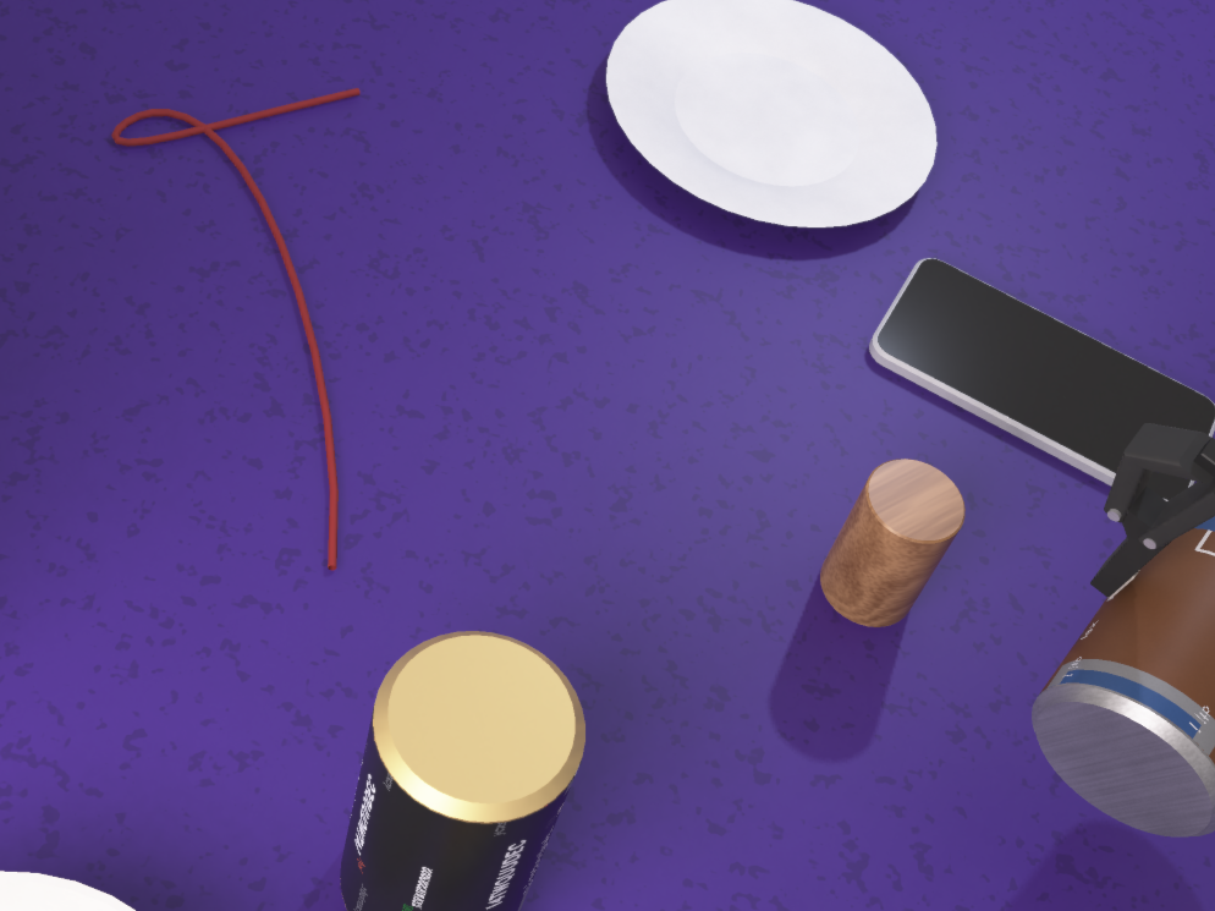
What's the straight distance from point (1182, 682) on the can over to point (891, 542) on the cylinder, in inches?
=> Approximately 5.3 inches.
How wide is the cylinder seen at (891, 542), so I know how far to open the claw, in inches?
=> Just about 1.6 inches.
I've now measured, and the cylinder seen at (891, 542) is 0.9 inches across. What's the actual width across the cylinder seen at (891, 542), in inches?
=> 0.9 inches
